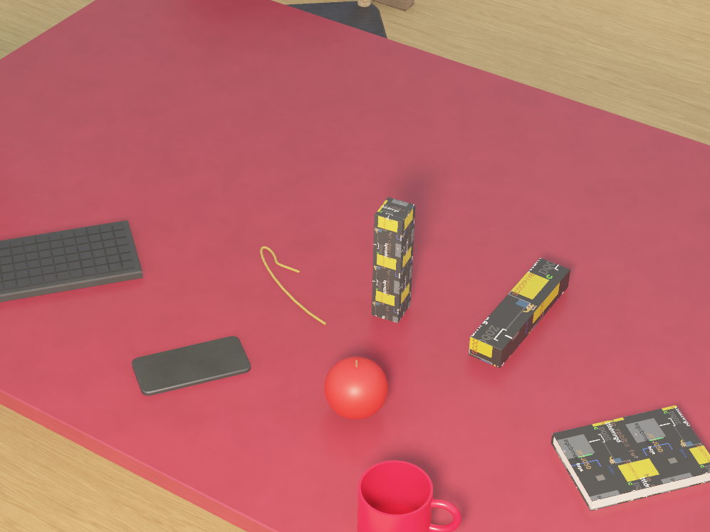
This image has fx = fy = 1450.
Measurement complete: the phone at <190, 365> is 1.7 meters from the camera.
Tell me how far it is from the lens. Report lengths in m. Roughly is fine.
1.7 meters.
